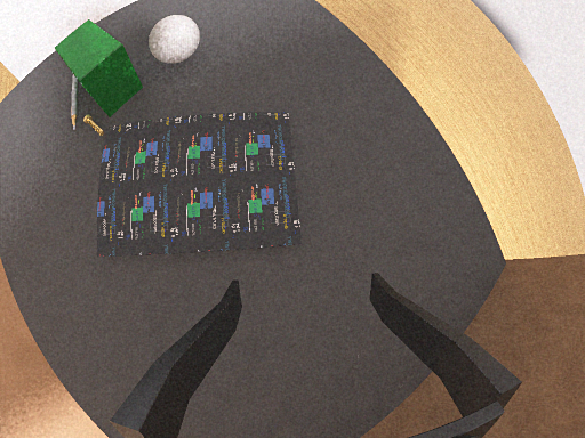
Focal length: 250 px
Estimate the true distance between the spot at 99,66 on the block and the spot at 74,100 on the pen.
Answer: Roughly 11.1cm
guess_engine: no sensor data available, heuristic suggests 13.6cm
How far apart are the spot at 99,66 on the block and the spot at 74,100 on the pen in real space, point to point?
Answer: Roughly 11.1cm
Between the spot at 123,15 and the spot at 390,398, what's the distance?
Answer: Roughly 72.9cm
